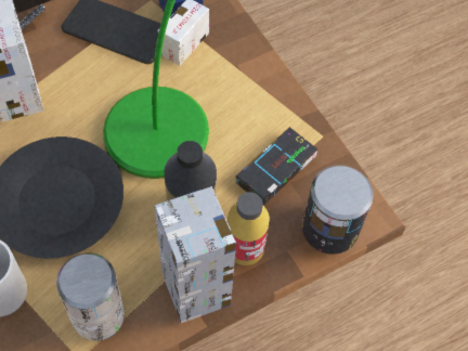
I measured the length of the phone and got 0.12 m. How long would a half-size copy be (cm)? 6 cm
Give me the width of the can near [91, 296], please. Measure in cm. approximately 5.1 cm
